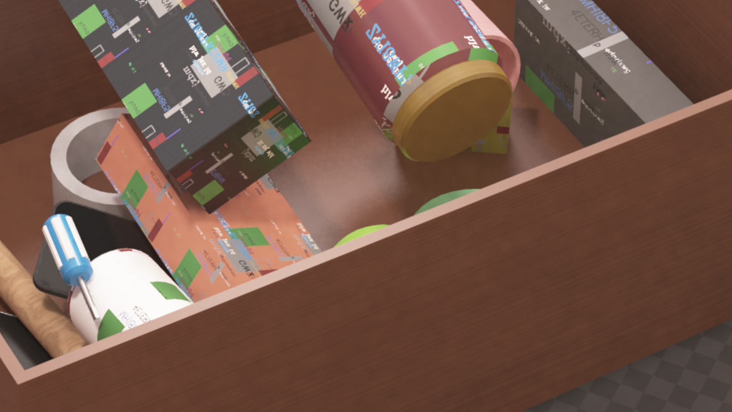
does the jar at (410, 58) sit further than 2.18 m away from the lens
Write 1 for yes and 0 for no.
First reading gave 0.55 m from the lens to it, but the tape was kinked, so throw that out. 0
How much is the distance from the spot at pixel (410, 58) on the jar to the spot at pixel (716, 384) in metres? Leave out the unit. 0.32
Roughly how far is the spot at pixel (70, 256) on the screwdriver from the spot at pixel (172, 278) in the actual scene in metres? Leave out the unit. 0.1
